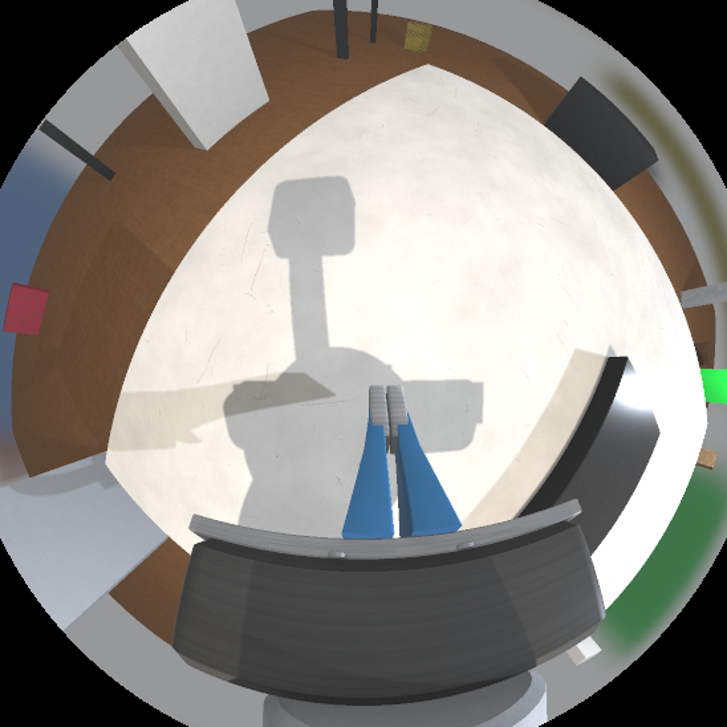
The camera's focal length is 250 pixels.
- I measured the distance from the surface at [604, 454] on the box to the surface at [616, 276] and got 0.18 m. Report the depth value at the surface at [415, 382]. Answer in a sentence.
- The surface at [415, 382] is at a depth of 0.153 m.
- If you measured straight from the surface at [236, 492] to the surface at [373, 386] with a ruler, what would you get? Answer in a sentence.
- The direct distance between the surface at [236, 492] and the surface at [373, 386] works out to 0.132 m.
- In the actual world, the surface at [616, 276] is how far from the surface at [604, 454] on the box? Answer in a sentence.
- The vector from the surface at [604, 454] on the box to the surface at [616, 276] has a length of 0.18 m.
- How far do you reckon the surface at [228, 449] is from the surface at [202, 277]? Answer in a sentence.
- A string stretched from the surface at [228, 449] to the surface at [202, 277] would measure 0.126 m.
